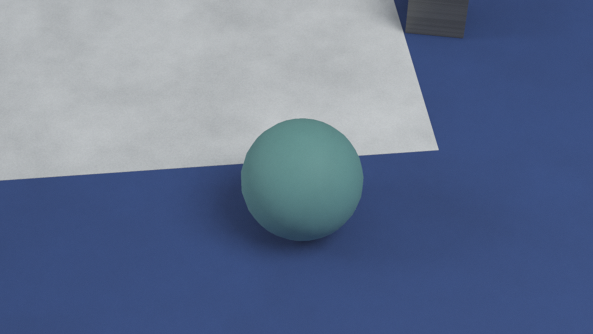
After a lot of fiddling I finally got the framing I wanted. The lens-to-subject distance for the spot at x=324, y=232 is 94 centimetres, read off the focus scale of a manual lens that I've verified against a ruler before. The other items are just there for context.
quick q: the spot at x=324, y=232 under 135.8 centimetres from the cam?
yes
